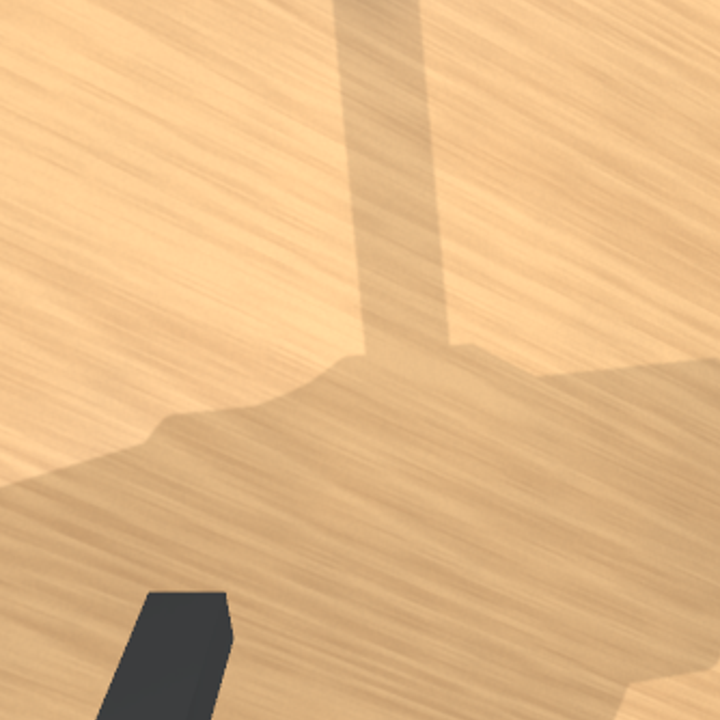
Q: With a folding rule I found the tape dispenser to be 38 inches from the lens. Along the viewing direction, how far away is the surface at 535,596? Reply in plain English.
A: Depth: 6.1 inches.
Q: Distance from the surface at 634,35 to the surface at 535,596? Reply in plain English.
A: Just about 4.1 inches.
